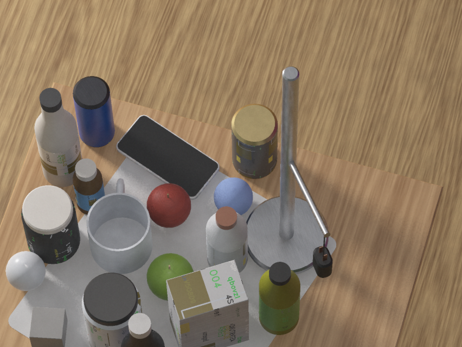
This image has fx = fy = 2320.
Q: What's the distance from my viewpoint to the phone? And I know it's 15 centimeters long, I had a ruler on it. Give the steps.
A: Physical span = 15.0 cm (as stated)
Endpoints: (127, 130), (208, 183)
Apparent span = √((208 - 127)² + (183 - 130)²) = 97 px
Distance = focal length · physical span / apparent span = 2320 · 15.0 / 97 = 358.8 cm
